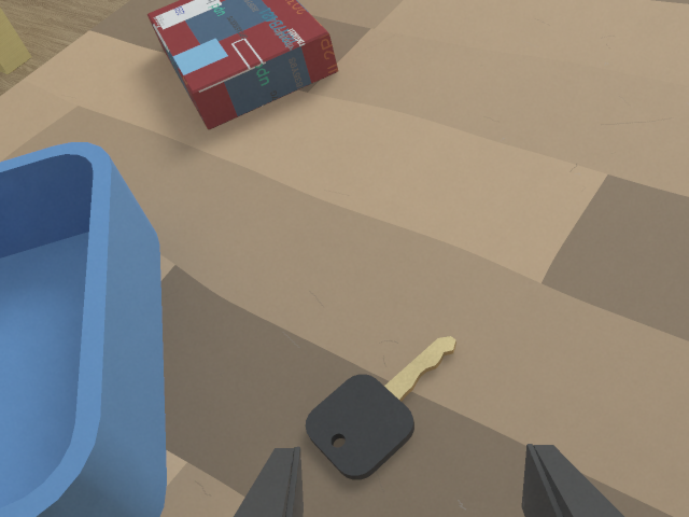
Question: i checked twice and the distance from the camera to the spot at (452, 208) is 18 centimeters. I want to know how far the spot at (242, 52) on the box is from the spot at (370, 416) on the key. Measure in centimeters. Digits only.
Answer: 13.6

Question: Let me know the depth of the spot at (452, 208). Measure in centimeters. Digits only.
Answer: 18

